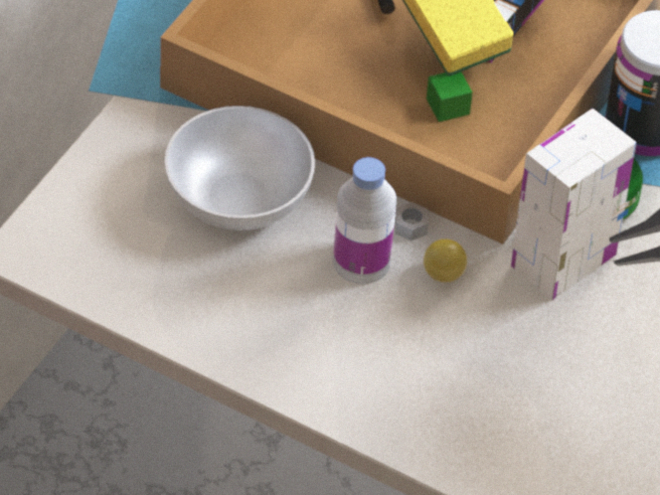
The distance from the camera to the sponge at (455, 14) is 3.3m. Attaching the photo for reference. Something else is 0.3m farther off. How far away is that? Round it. 3.6m
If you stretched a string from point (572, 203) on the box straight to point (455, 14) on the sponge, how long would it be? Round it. 0.3m
